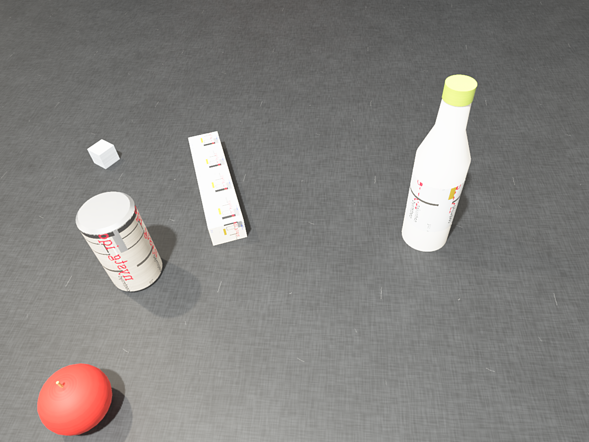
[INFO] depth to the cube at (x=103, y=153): 73 centimeters.
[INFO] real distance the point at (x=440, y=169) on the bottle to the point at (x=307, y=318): 23 centimeters.
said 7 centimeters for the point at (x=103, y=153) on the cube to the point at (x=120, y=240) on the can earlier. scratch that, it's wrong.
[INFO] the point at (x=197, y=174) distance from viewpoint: 67 centimeters.
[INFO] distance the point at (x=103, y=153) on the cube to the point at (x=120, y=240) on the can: 28 centimeters.
